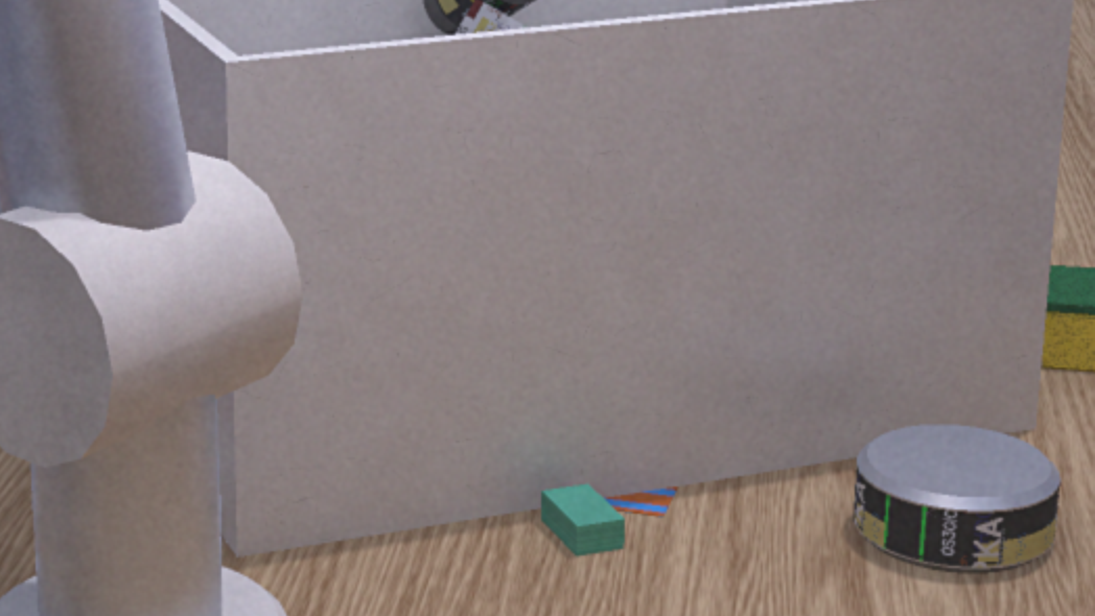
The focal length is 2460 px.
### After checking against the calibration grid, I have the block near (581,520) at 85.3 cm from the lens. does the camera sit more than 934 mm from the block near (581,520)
no

